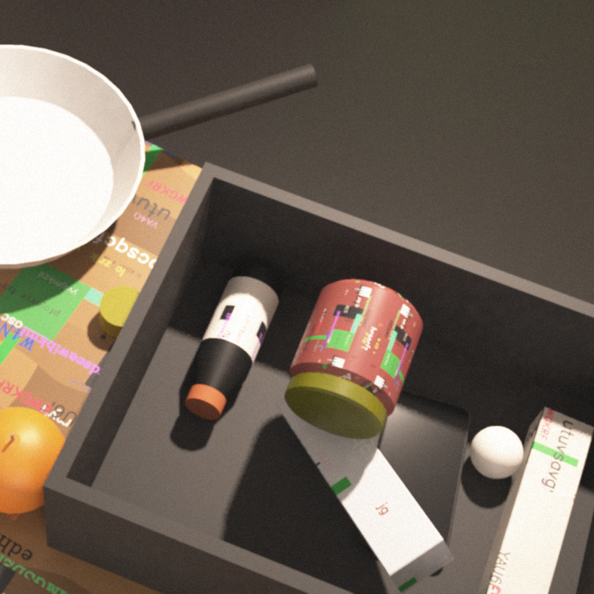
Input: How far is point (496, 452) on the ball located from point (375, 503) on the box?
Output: Roughly 13 centimetres.
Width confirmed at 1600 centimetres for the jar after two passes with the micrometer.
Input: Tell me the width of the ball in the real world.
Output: Roughly 4 centimetres.
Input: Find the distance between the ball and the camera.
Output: Roughly 90.8 centimetres.
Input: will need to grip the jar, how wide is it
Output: Roughly 7.9 centimetres. The 1600 centimetres figure must have the wrong number or unit.
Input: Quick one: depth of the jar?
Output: Roughly 82.1 centimetres.
